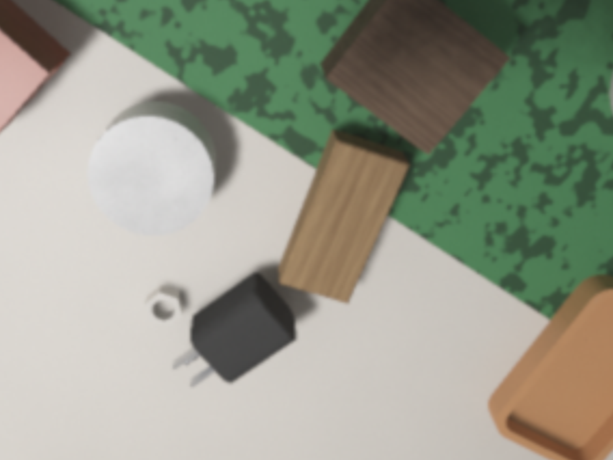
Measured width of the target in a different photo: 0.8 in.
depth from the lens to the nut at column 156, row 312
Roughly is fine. Approximately 15 in.
